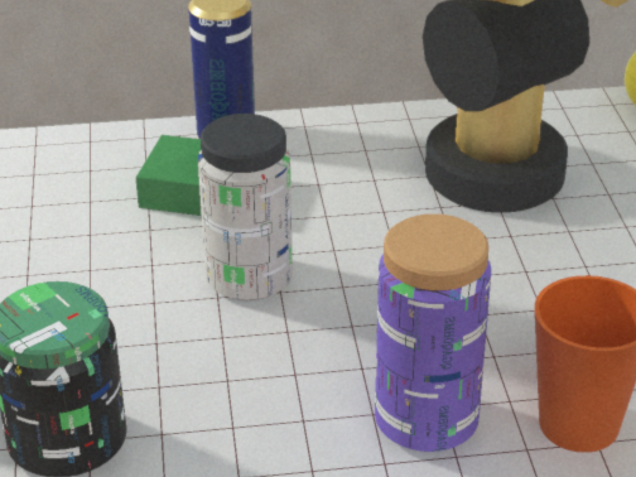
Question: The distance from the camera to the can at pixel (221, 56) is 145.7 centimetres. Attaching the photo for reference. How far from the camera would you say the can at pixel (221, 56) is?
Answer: The depth is 145.7 centimetres.

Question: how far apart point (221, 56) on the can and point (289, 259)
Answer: I get 26.6 centimetres.

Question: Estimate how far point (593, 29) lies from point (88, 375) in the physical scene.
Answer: Straight line: 120.7 centimetres.

